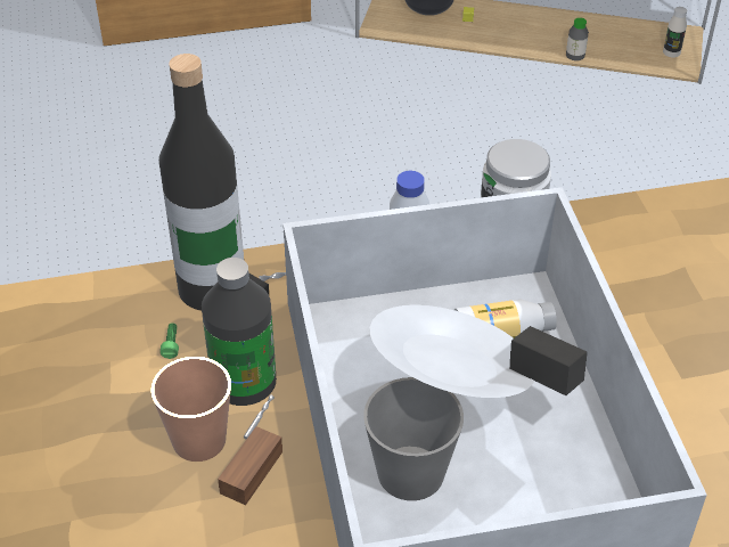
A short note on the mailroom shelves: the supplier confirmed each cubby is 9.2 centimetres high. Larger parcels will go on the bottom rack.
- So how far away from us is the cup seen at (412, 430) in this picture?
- 119.6 centimetres
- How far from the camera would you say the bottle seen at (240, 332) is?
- 117.6 centimetres
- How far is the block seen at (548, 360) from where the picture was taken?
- 114.7 centimetres
